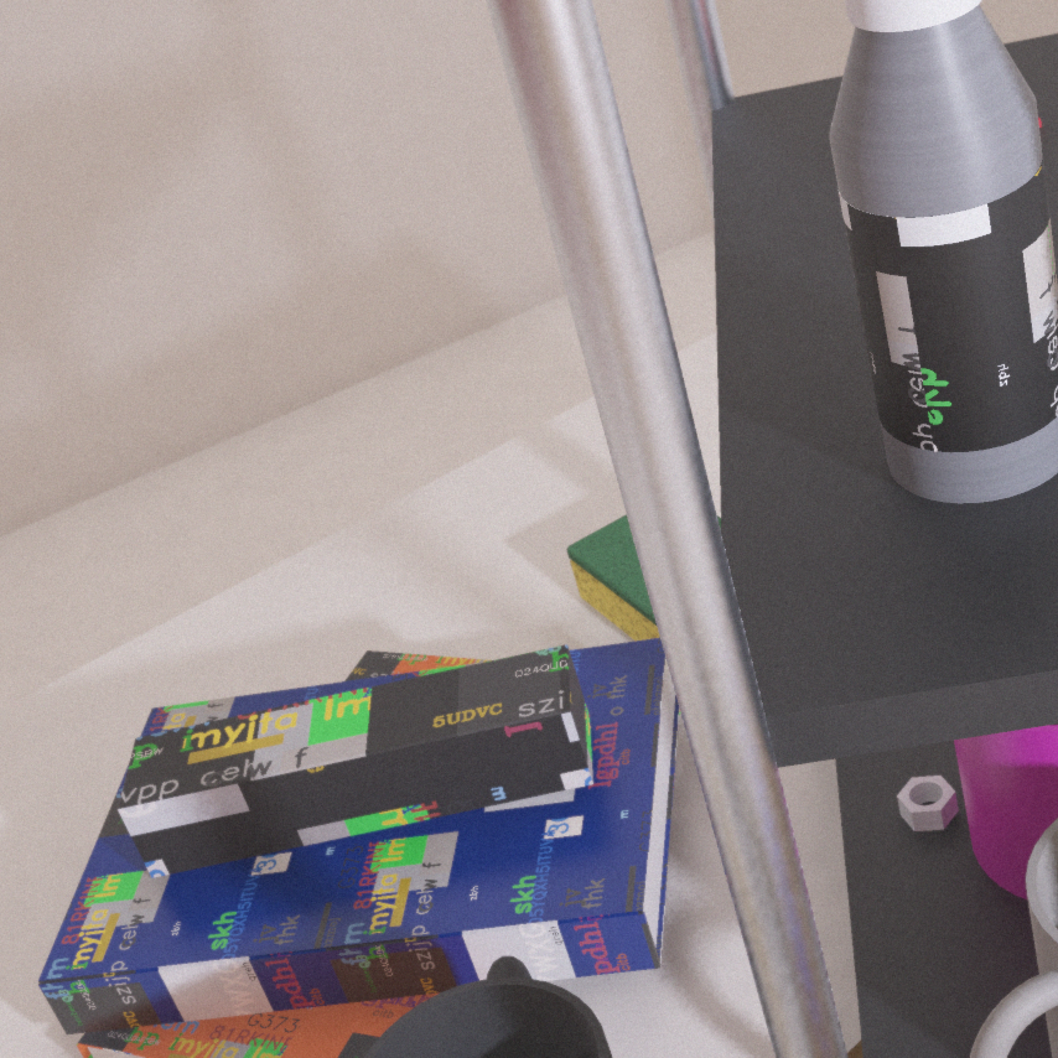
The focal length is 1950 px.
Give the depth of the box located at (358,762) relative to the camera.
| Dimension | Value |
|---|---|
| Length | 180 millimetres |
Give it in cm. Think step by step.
Actual size ≈ 18.0 cm (as stated)
Opposite edges: (120, 812), (587, 712)
Size in pixels = √((587 − 120)² + (812 − 712)²) = 478 px
Depth = focal length × actual size ÷ size in pixels = 1950 × 18.0 ÷ 478 = 73.4 cm
